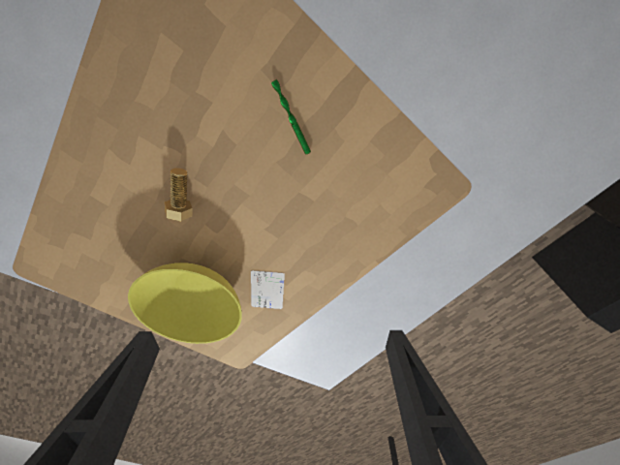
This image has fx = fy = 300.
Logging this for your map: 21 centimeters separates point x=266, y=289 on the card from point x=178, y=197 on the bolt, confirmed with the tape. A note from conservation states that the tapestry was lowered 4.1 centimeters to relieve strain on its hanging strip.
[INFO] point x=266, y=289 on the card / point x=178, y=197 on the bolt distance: 21 centimeters
